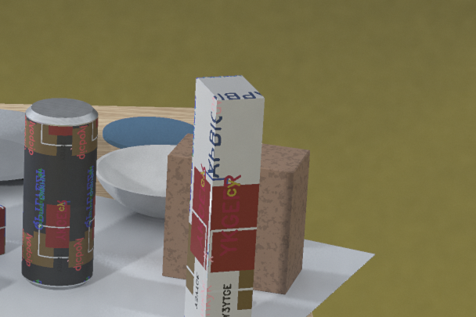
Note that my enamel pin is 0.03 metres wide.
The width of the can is 0.05 metres.
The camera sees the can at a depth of 1.79 metres.
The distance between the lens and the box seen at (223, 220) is 1.67 metres.
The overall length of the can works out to 0.14 metres.
